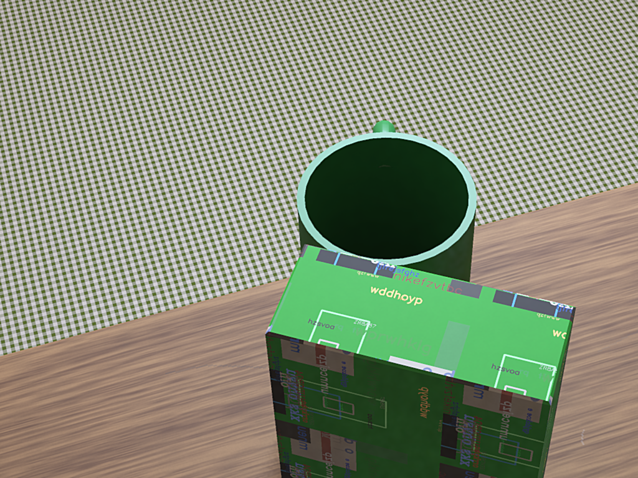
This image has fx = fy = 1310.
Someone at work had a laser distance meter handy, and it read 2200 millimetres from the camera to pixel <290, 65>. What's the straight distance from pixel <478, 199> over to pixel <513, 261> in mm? About 1206 millimetres
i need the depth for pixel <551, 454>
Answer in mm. About 708 millimetres
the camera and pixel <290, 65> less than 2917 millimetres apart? Yes
